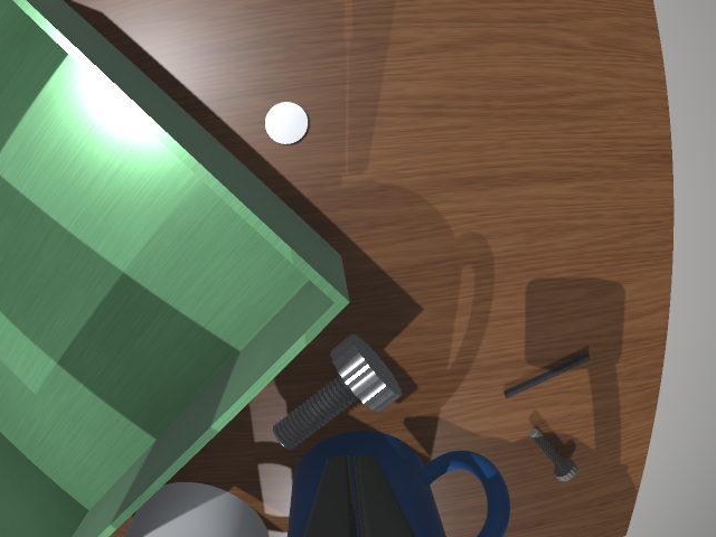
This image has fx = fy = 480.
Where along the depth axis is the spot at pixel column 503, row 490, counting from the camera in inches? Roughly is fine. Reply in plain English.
The camera is separated from the spot at pixel column 503, row 490 by 7 inches.
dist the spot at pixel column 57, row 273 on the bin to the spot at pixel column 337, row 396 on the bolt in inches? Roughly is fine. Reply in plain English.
As the crow flies, the spot at pixel column 57, row 273 on the bin to the spot at pixel column 337, row 396 on the bolt is 6 inches.
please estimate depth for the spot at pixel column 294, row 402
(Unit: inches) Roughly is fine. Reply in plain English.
Measured from the camera, the spot at pixel column 294, row 402 is 10 inches away.
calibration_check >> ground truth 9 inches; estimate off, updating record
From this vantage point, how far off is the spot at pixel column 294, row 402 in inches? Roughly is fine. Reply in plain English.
The depth at the spot at pixel column 294, row 402 is 9 inches.
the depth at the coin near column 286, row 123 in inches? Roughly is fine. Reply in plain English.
The depth at the coin near column 286, row 123 is 8 inches.
